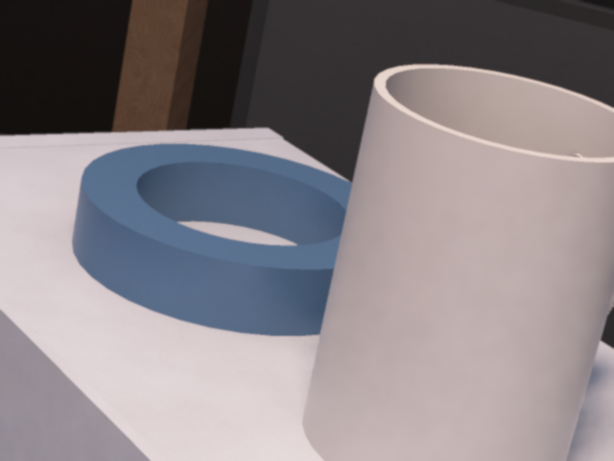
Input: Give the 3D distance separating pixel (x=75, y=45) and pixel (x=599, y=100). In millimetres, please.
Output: 2738
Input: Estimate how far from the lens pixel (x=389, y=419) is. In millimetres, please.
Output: 425
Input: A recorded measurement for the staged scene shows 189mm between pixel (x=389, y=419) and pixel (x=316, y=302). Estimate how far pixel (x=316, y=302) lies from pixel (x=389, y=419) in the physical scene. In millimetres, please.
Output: 189
